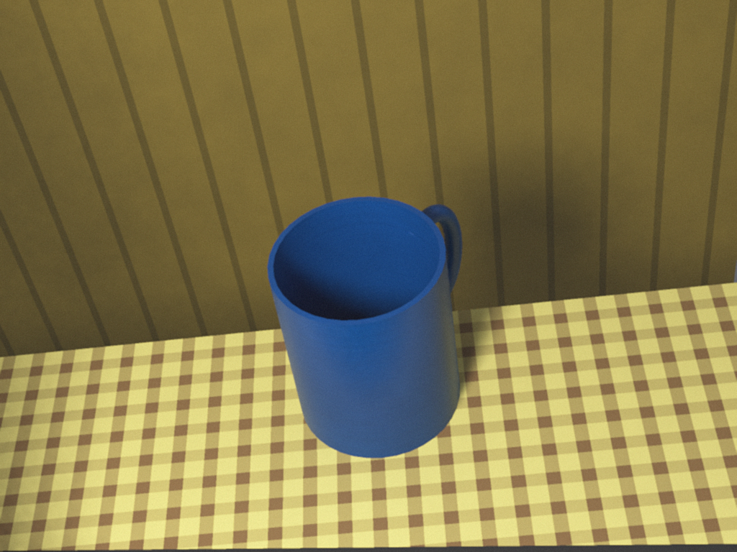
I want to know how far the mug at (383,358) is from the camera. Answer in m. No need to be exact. The distance from the camera to the mug at (383,358) is 0.64m.
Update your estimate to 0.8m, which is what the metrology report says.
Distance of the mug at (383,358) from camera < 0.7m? Nope
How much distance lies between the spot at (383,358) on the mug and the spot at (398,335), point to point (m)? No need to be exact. The vector from the spot at (383,358) on the mug to the spot at (398,335) has a length of 0.02m.
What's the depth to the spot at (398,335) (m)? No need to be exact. Along the camera's viewing axis, the spot at (398,335) is 0.79m out.
